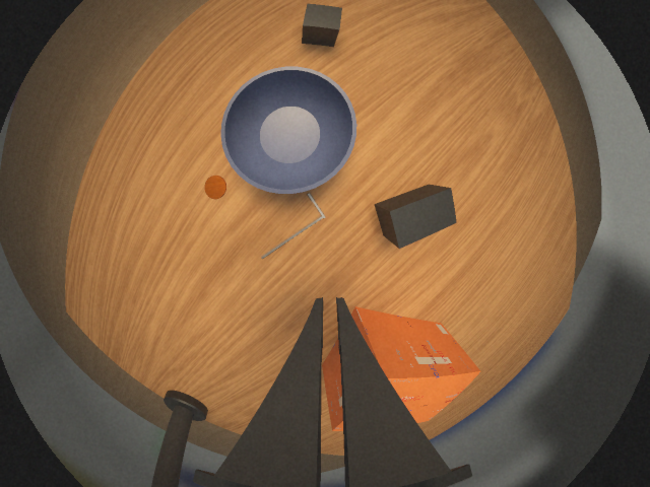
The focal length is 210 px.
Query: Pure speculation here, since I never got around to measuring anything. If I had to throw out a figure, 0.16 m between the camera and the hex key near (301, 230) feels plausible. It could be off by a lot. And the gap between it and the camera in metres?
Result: About 0.186 m.
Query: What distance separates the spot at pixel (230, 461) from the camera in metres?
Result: About 0.035 m.
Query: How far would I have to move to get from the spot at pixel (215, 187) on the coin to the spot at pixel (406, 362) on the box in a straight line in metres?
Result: About 0.225 m.
